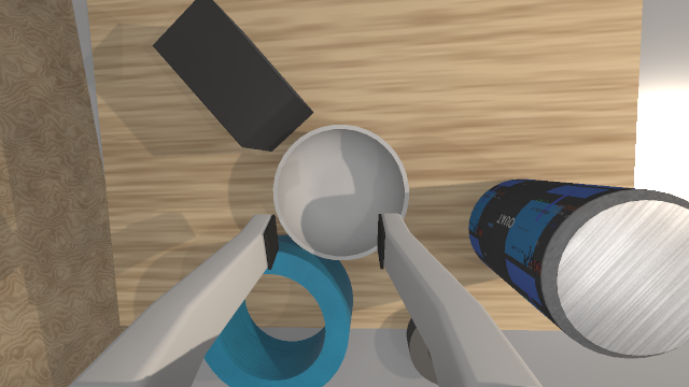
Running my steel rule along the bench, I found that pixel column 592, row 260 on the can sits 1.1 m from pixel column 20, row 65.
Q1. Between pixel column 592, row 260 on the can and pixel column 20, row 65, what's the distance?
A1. You said it's 1.1 m.

